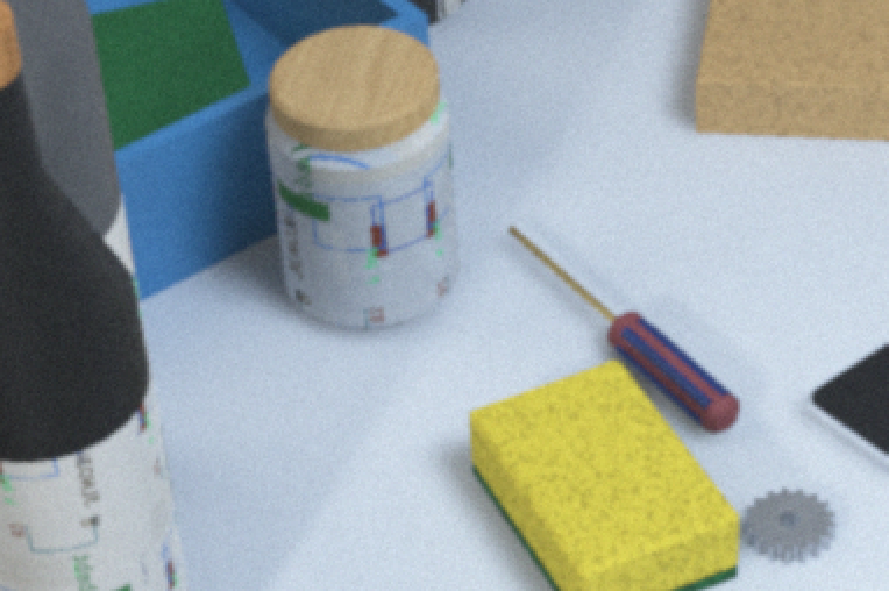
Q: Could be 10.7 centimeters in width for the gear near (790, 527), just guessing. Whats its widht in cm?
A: 3.3 centimeters
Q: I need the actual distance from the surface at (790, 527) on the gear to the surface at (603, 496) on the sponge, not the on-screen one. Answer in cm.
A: 7.4 centimeters
